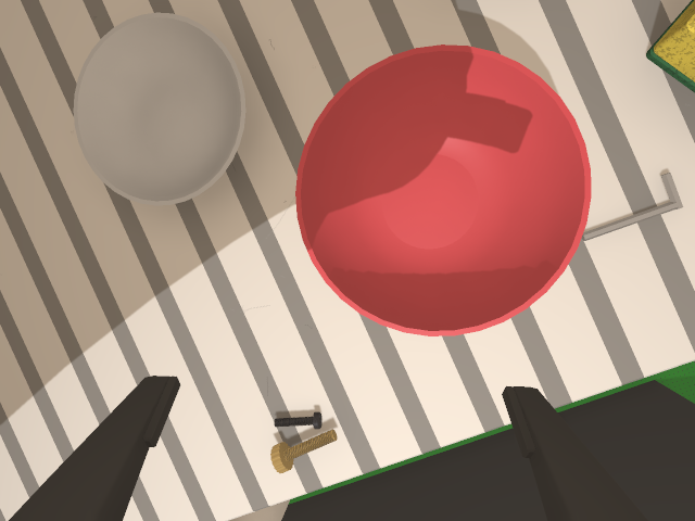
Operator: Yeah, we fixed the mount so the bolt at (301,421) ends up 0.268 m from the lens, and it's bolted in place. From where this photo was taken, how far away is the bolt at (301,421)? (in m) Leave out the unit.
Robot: 0.268
